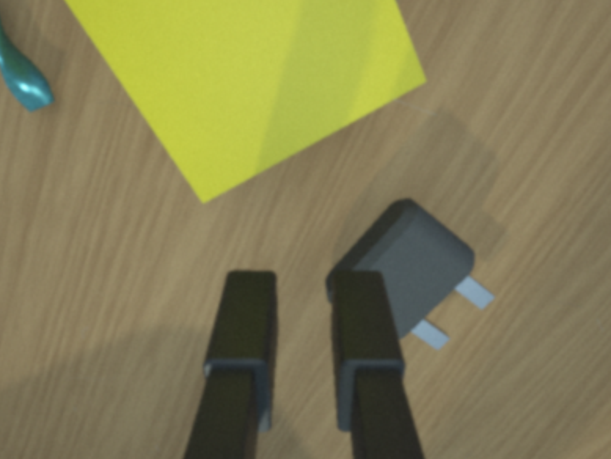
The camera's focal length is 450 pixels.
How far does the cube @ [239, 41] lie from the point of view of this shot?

8.3 centimeters

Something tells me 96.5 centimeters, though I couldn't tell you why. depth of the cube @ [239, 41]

8.3 centimeters

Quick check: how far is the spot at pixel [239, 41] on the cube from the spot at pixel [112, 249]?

9.7 centimeters

